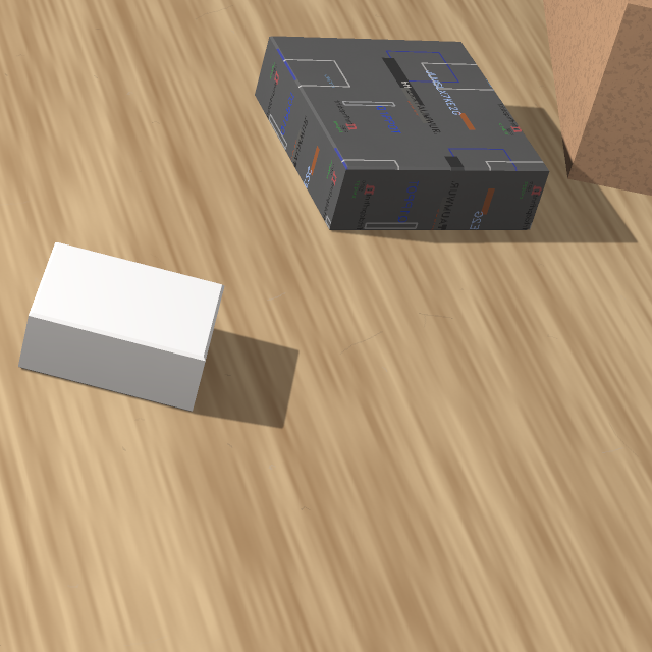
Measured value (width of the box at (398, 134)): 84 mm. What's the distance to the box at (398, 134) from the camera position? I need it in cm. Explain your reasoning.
Physical span = 8.4 cm (from the question)
Edges: (275, 132), (527, 139)
Span in the image = √((527 - 275)² + (139 - 132)²) = 252 px
Focal length ≈ 2560 px
Distance from the camera = focal length × physical span / span in the image = 2560 × 8.4 / 252 = 85.3 cm
